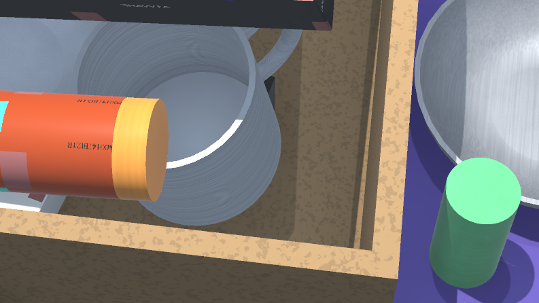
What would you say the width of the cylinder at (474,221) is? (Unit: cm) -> 3.6 cm
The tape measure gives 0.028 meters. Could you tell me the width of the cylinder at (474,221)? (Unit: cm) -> 2.8 cm
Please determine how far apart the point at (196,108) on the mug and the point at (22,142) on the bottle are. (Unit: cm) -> 13.1 cm
